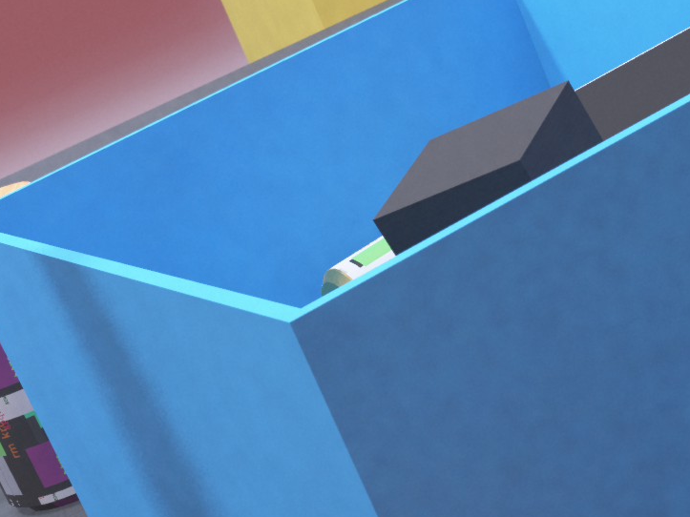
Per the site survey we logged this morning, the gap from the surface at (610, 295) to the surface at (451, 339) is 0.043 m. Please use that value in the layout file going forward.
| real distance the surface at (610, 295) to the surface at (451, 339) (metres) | 0.043 |
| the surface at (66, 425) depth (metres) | 0.706 |
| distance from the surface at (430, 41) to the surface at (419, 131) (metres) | 0.043 |
